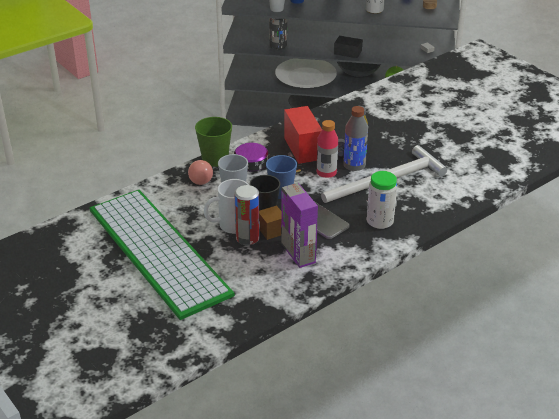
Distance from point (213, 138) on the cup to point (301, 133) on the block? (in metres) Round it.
0.2 m
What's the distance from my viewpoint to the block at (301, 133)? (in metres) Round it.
2.3 m
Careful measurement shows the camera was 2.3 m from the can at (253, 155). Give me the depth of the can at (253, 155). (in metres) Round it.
2.3 m
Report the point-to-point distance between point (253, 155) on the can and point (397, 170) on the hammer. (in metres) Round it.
0.4 m
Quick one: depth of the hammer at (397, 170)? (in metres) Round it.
2.3 m
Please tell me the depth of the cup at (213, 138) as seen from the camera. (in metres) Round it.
2.3 m
